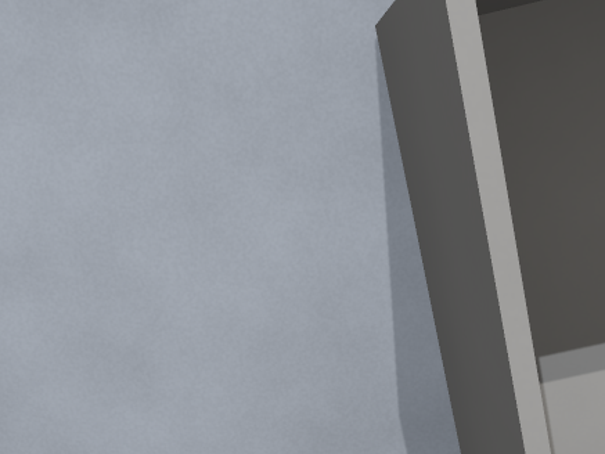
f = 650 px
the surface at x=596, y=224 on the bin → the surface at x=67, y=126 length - 102 mm
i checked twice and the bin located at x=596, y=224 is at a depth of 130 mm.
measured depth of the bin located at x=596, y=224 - 130 mm
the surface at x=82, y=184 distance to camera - 136 mm
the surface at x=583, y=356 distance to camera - 135 mm
